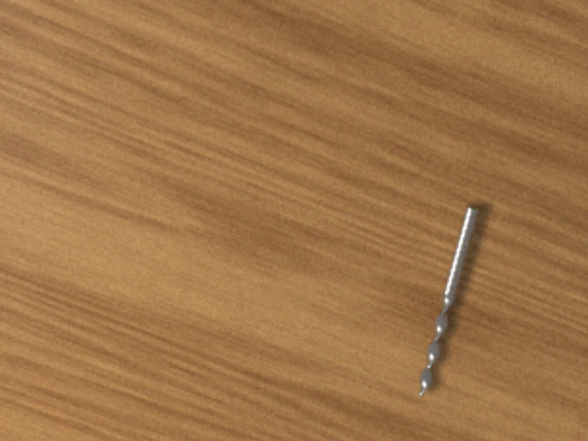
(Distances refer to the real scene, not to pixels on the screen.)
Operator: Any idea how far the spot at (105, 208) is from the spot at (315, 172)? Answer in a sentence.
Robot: The spot at (105, 208) and the spot at (315, 172) are 5.3 cm apart.
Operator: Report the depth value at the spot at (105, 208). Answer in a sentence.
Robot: The camera sees the spot at (105, 208) at a depth of 25.4 cm.
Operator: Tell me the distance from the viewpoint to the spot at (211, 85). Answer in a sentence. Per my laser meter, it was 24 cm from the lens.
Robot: Along the camera's viewing axis, the spot at (211, 85) is 24 cm out.
